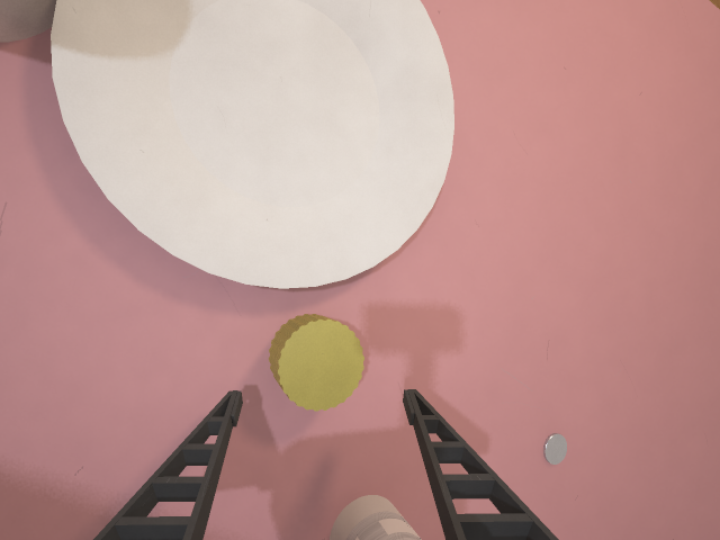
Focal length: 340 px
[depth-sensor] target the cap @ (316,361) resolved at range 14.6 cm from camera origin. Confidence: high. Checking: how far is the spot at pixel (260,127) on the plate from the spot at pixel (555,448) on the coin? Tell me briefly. It comes to 26.1 cm.
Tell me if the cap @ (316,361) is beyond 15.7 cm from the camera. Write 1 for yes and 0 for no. 0
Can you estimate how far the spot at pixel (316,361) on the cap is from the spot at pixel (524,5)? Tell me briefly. I get 25.6 cm.
